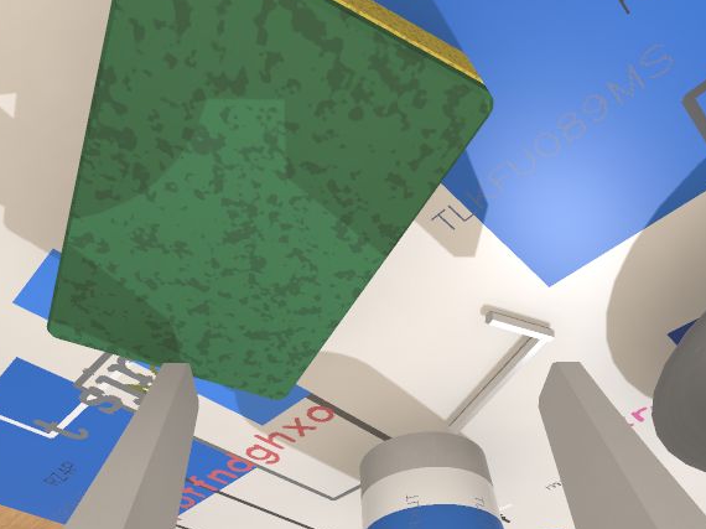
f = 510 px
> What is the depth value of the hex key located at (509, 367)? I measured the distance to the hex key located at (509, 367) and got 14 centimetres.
14 centimetres.
